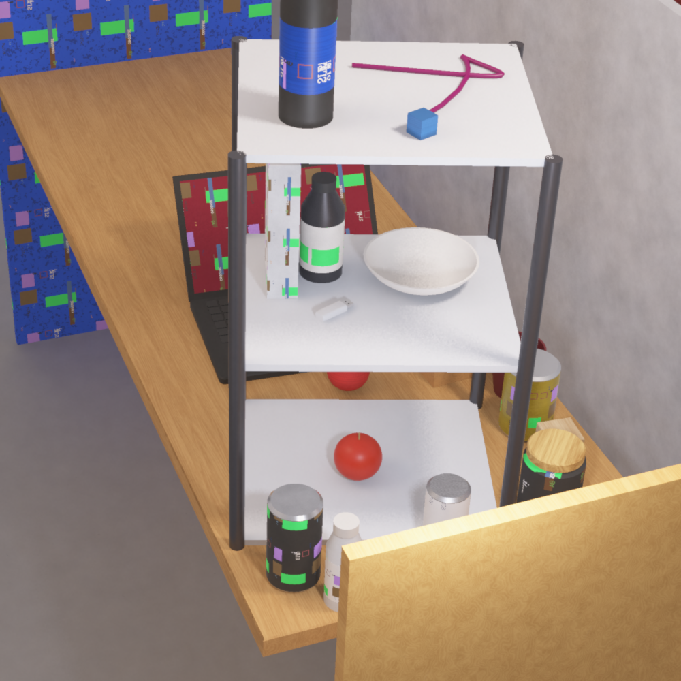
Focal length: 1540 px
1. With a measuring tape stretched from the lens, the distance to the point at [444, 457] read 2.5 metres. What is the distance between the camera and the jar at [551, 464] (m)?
2.32 m
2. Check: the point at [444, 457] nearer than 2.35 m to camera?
no
